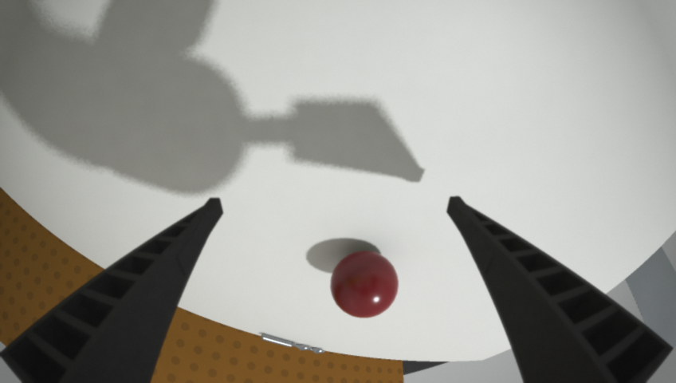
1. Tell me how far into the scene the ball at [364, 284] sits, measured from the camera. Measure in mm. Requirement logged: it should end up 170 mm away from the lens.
approx. 125 mm
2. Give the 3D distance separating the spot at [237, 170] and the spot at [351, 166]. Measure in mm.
approx. 53 mm
